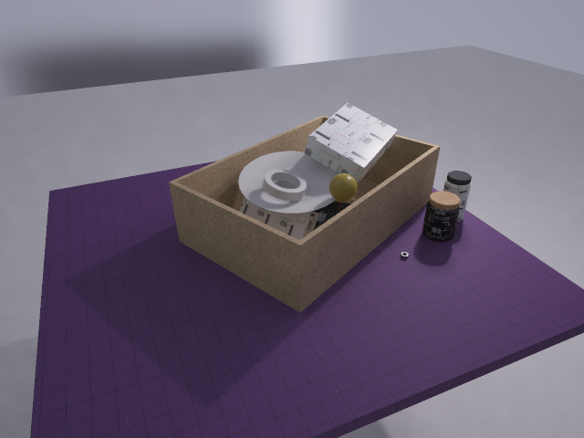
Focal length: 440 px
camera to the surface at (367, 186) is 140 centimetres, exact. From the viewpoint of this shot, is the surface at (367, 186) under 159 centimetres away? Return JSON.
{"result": true}
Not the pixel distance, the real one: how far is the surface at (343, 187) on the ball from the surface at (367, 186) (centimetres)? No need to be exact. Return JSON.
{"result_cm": 38}
